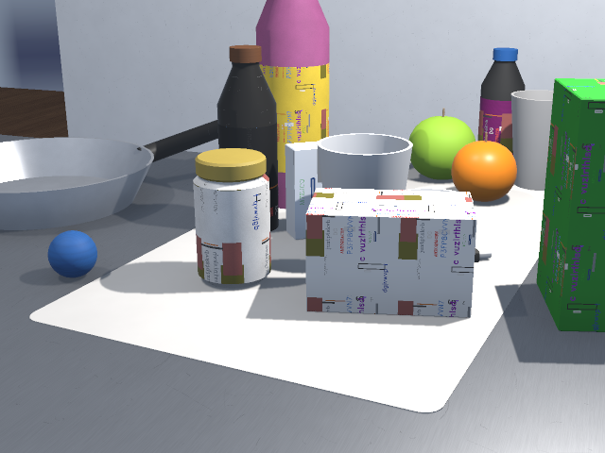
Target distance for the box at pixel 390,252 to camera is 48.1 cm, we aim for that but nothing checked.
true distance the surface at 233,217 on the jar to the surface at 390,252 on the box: 13.1 cm.
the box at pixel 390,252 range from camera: 61.5 cm.
